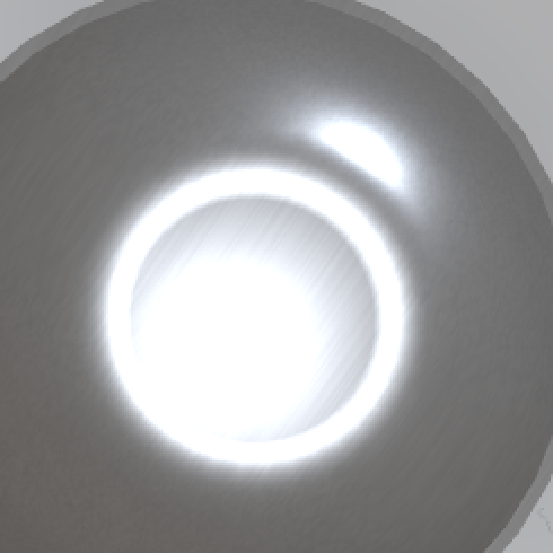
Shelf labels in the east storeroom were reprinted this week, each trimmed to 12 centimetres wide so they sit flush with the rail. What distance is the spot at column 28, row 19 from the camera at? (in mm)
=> 239mm
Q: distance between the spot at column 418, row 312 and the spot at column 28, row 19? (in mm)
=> 118mm
